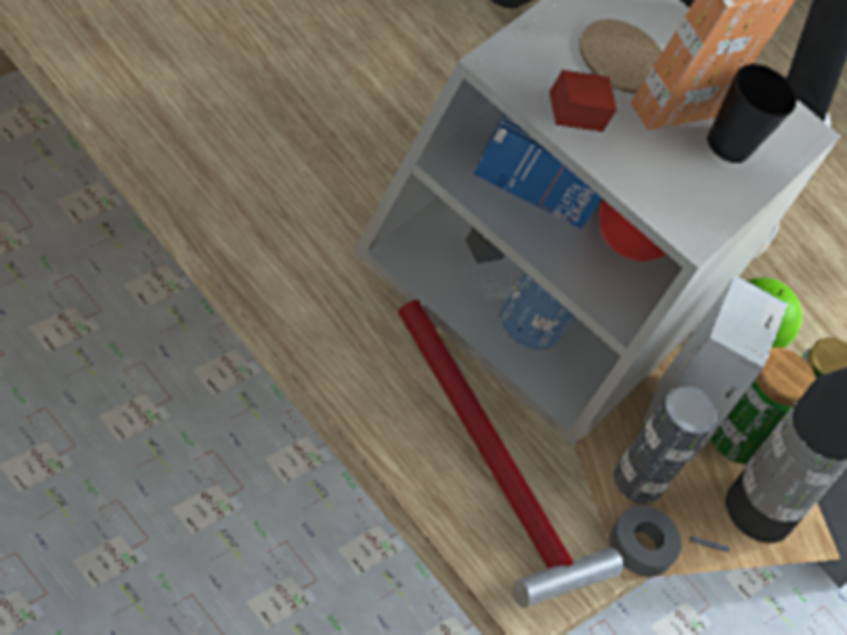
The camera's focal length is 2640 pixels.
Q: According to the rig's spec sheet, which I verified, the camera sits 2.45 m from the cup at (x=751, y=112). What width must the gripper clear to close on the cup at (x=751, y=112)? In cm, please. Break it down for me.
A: Distance = 245.0 cm, as given
Edge pixels: (725, 94), (771, 134)
Size in the image = √((771 − 725)² + (134 − 94)²) = 61 px
Physical size = distance × size in the image / focal length = 245.0 × 61 / 2640 = 5.7 cm
